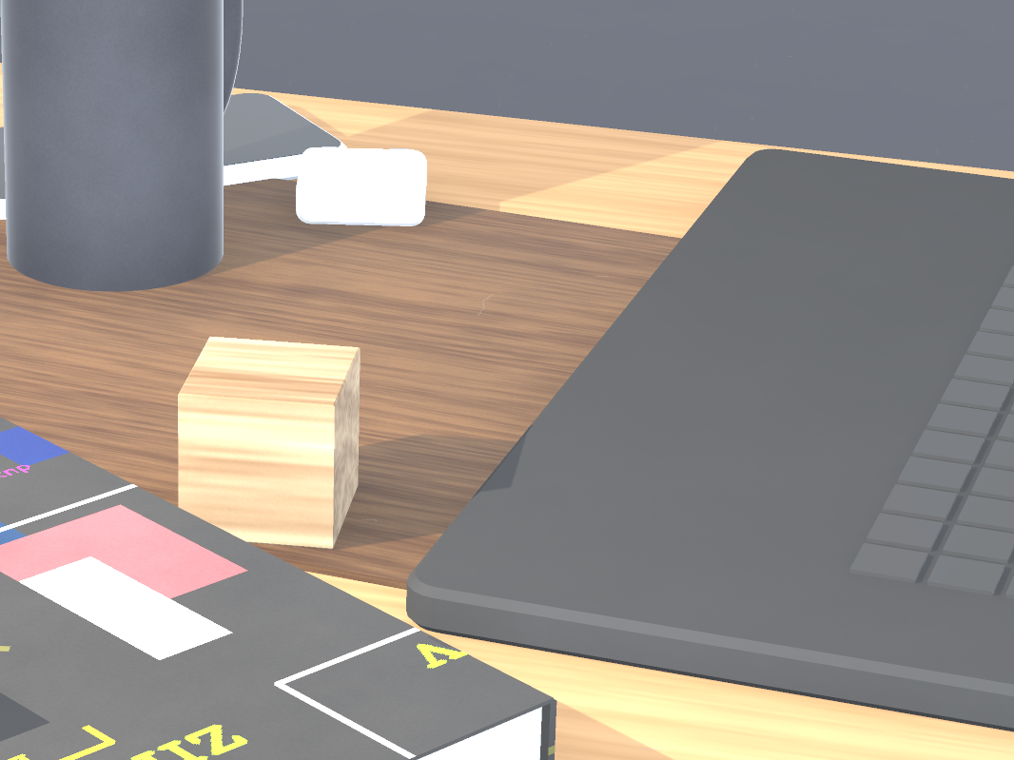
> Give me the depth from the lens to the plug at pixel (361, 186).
108.9 centimeters
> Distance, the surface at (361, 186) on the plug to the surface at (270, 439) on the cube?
23.6 centimeters
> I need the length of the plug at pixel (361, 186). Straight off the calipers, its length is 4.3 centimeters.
4.3 centimeters
